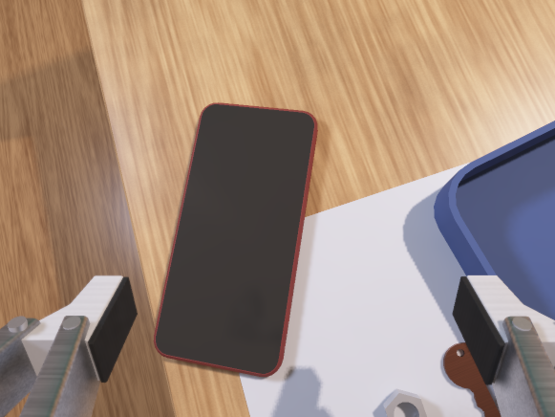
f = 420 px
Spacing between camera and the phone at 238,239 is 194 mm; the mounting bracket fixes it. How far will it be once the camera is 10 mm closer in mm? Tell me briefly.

That comes to 184 mm.

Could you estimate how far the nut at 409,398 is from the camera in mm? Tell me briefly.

The nut at 409,398 is at a depth of 170 mm.

